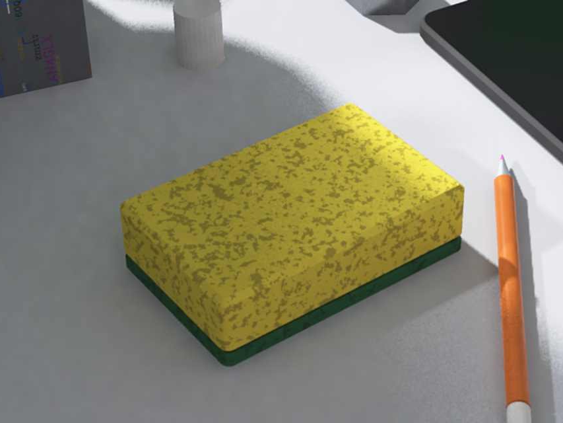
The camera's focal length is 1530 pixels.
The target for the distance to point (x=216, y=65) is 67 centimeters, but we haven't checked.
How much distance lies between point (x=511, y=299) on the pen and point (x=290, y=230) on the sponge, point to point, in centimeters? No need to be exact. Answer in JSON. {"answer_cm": 8}
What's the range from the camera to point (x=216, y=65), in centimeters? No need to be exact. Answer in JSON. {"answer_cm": 63}
